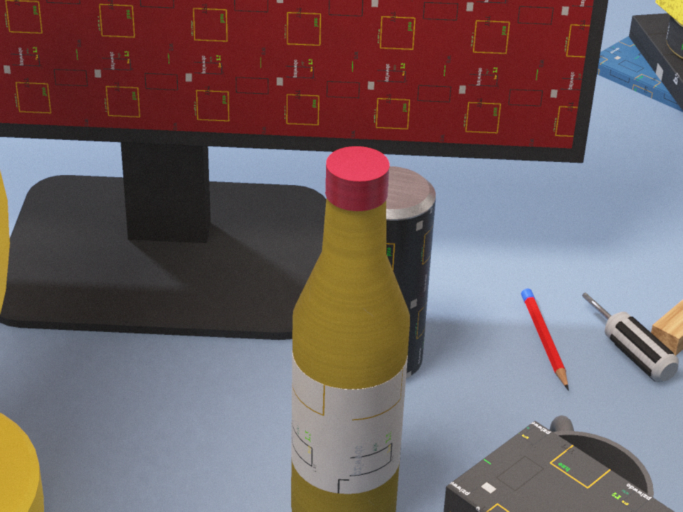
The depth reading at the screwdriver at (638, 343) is 90 cm.
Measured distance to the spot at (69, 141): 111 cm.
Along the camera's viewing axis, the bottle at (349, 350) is 70 cm out.
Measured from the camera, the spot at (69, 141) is 111 cm away.
